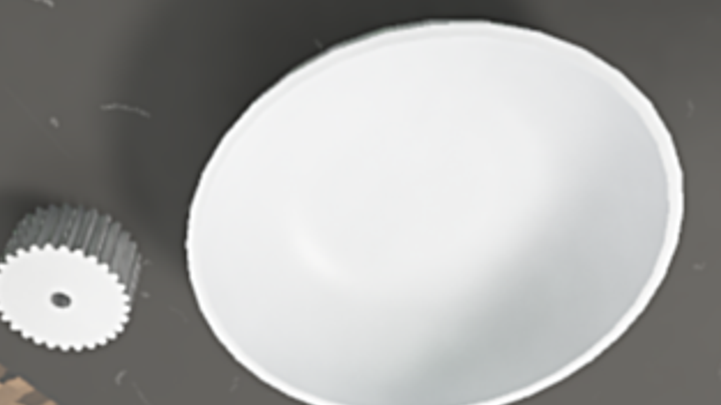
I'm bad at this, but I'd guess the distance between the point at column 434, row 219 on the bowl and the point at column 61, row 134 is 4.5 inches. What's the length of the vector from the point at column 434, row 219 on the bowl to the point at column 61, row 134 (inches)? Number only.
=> 4.9
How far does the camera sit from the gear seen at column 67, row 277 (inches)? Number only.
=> 9.2
